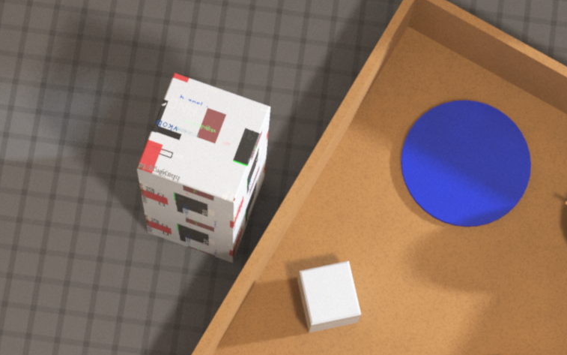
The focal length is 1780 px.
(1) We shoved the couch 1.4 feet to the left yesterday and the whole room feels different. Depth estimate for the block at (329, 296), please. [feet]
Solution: Approx. 4.4 feet
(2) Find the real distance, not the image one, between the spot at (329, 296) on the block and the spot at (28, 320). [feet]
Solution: Approx. 0.8 feet
